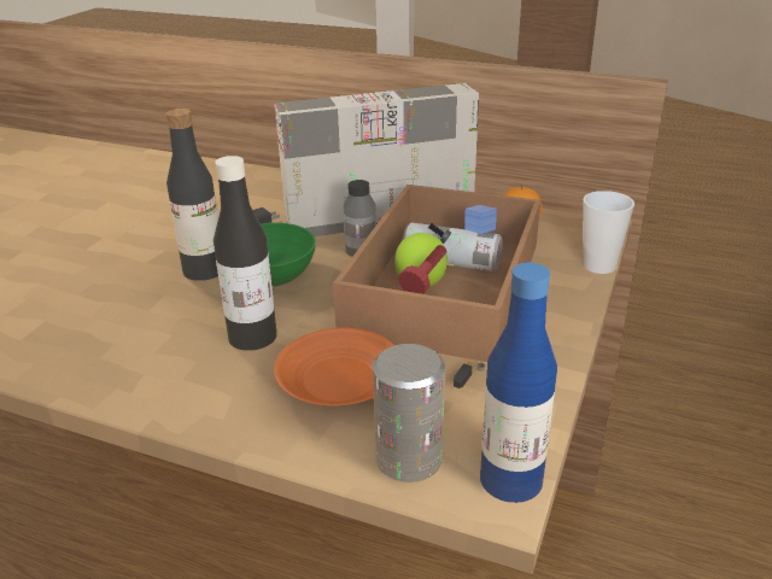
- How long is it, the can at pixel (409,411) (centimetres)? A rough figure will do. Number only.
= 13
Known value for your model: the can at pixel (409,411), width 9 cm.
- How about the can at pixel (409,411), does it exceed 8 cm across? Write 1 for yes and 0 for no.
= 1
